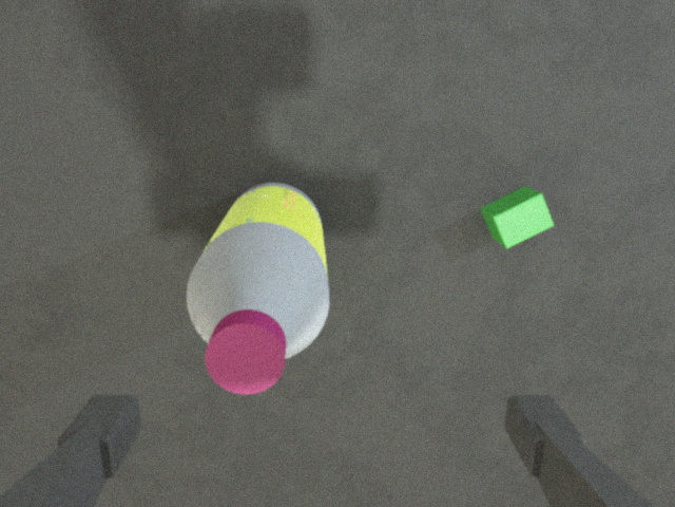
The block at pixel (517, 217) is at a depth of 35.7 cm.
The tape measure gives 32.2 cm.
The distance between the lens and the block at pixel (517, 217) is 32.2 cm.
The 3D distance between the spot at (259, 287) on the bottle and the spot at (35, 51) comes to 22.2 cm.
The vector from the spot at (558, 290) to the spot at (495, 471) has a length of 15.5 cm.
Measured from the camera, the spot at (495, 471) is 41.2 cm away.
